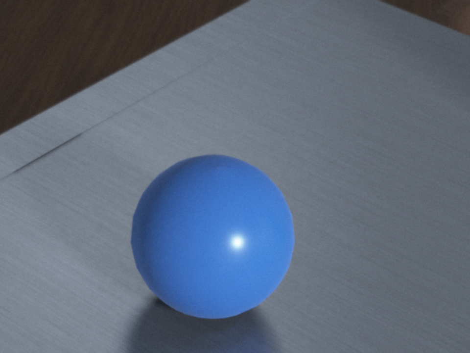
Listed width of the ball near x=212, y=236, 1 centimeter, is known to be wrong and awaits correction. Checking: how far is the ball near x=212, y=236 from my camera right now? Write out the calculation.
Physical span ≈ 4.2 cm
Edge pixels: (154, 178), (270, 294)
Span in the image = √((270 - 154)² + (294 - 178)²) = 164 px
Focal length ≈ 1280 px
Distance from the camera = focal length × physical span / span in the image = 1280 × 4.2 / 164 = 32.8 cm
